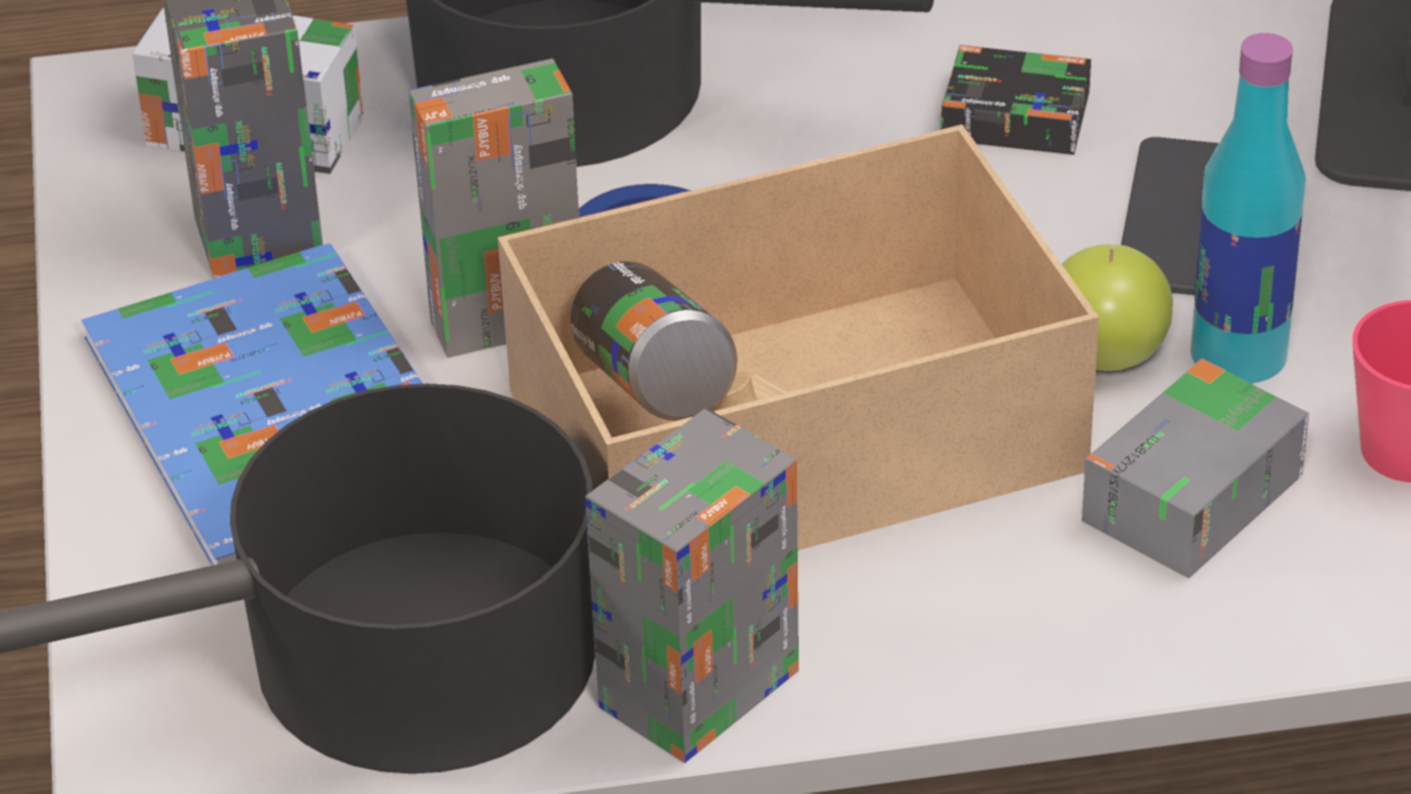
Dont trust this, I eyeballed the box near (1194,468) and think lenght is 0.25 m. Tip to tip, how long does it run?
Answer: 0.13 m
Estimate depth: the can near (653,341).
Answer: 2.09 m
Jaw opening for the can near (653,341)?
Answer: 0.06 m
